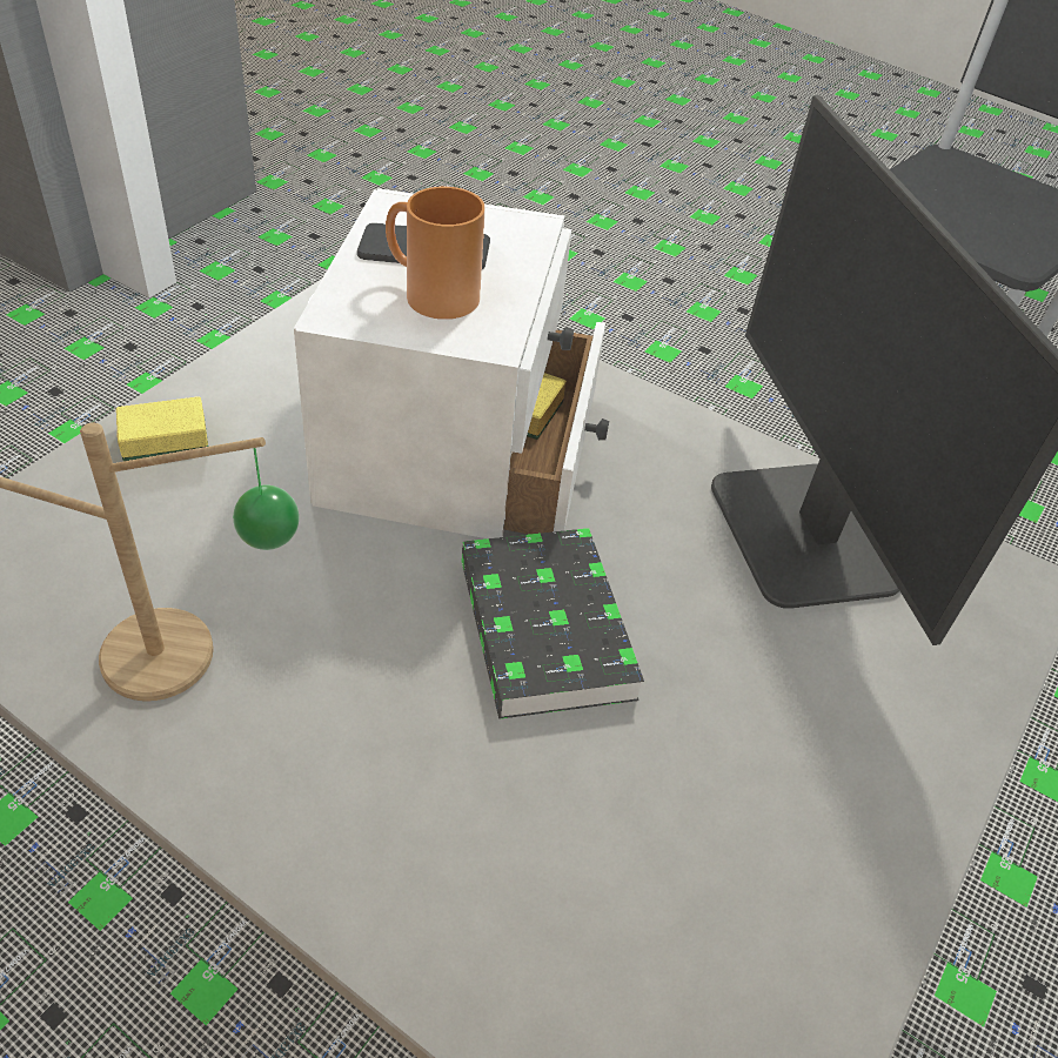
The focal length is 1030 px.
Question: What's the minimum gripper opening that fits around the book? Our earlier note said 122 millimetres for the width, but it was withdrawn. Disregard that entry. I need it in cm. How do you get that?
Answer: Depth ≈ 110.0 cm
Opposite edges: (480, 637), (616, 605)
Size in pixels = √((616 - 480)² + (637 - 605)²) = 140 px
Real size = depth × size in pixels / focal length = 110.0 × 140 / 1030 = 15.0 cm
